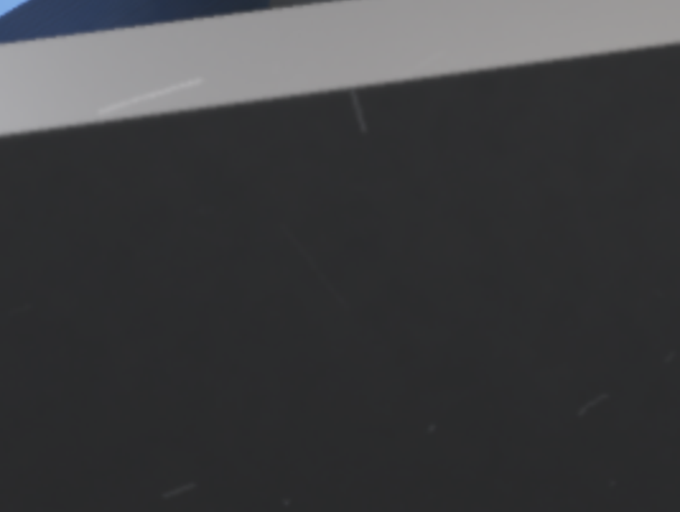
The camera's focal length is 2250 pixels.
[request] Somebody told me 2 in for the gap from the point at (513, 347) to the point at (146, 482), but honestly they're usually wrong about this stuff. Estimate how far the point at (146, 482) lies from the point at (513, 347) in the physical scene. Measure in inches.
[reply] 2.5 in
